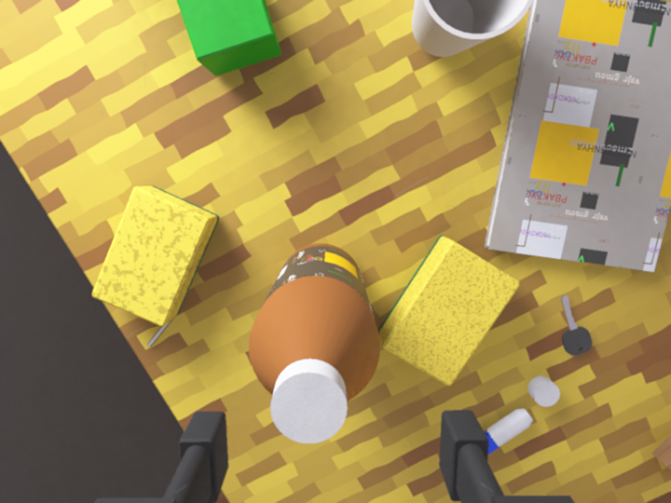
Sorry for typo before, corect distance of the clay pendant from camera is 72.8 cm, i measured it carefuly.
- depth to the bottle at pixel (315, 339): 21.1 cm.
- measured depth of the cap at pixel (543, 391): 39.7 cm.
